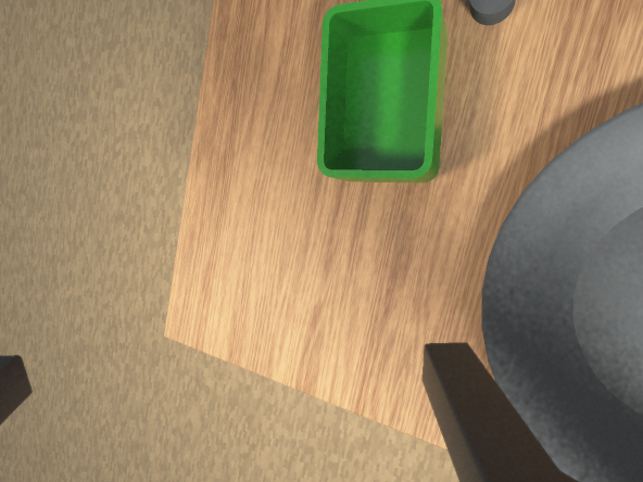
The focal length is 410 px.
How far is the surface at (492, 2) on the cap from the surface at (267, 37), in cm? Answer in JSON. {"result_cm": 16.9}
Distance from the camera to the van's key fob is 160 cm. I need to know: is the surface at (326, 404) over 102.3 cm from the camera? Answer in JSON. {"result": true}
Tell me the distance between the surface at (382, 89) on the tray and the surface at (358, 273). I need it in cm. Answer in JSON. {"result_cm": 13.7}
